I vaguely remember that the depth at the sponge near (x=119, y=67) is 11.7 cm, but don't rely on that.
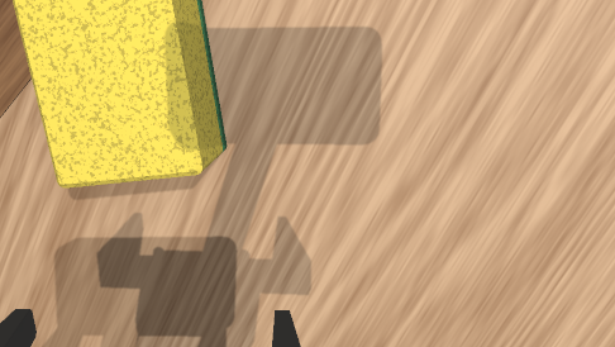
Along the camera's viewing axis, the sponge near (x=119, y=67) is 25 cm out.
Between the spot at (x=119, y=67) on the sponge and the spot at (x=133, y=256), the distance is 10.3 cm.
